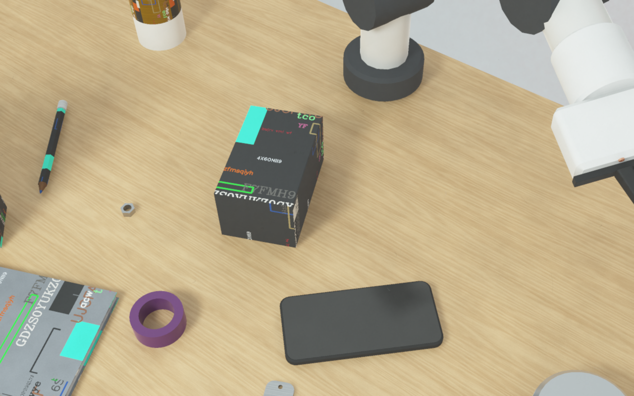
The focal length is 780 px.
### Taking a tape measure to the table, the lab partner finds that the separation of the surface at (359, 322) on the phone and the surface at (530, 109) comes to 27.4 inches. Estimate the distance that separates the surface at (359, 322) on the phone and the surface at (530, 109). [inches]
27.4 inches.

